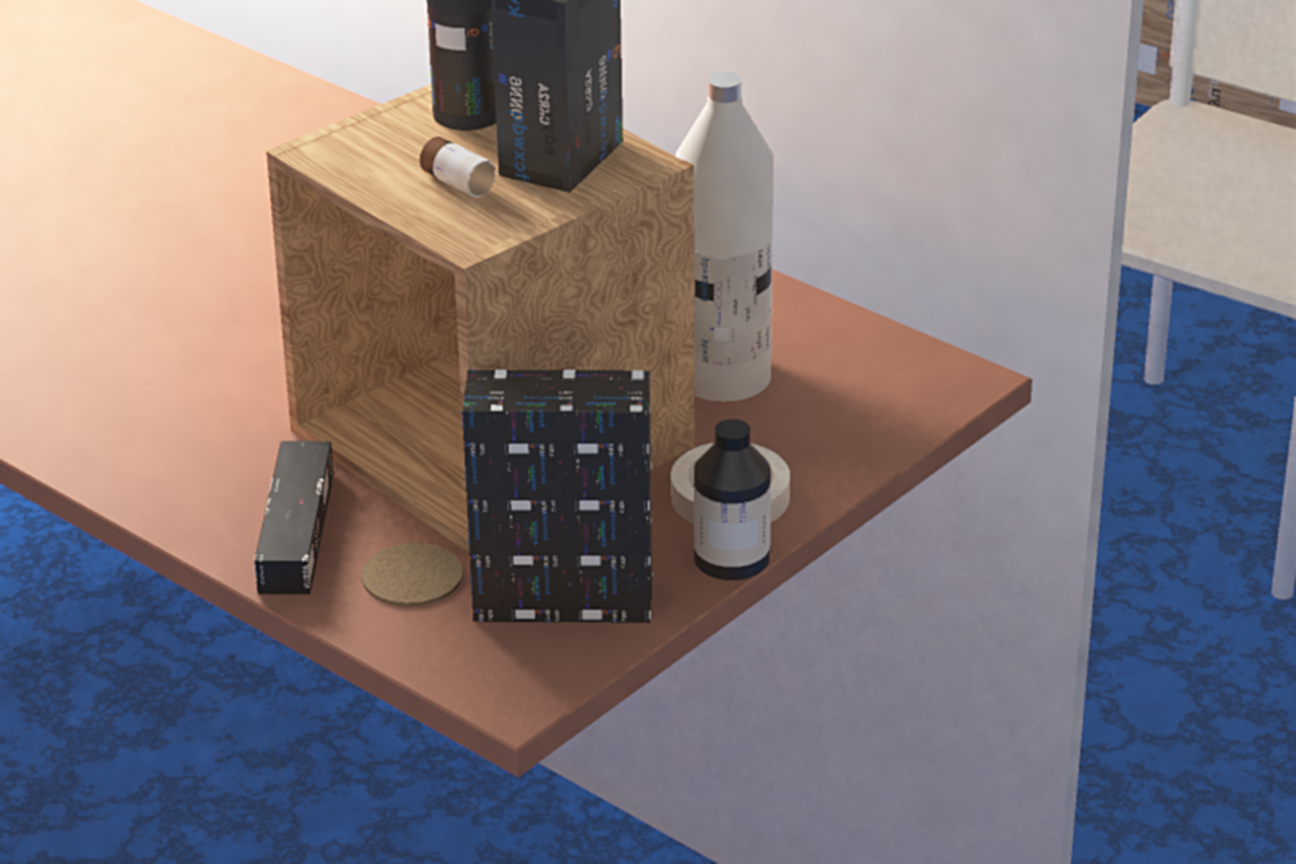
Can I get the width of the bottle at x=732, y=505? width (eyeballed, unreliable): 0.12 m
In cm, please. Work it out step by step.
Distance ≈ 266.4 cm
Edge pixels: (694, 499), (770, 499)
Span in the image = 770 - 694 = 76 px
Focal length ≈ 3170 px
Physical span = distance * span in the image / focal length = 266.4 * 76 / 3170 = 6.4 cm
